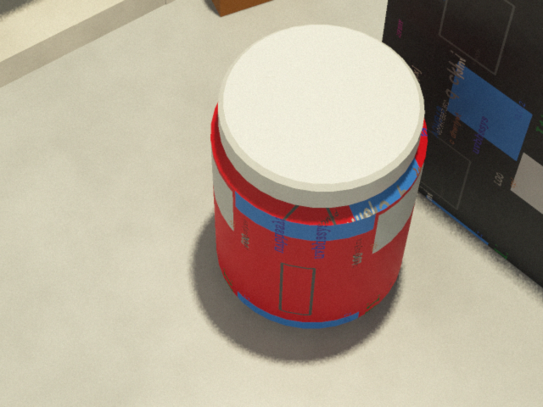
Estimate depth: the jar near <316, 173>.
421 mm.
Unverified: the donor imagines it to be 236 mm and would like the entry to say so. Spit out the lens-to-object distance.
421 mm.
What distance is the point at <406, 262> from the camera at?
532 mm.
